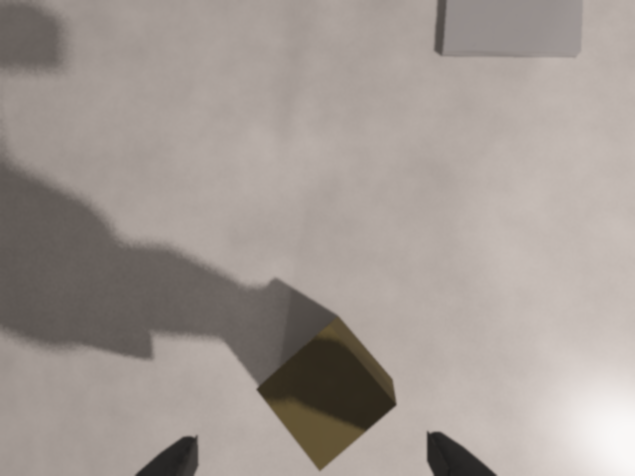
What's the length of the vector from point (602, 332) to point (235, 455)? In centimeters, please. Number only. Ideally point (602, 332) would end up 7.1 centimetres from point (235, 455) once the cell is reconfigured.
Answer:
21.8
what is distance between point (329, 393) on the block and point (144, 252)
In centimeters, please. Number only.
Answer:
15.2
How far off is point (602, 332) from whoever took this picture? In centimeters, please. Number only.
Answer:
21.3
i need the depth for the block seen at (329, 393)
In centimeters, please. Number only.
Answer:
18.4
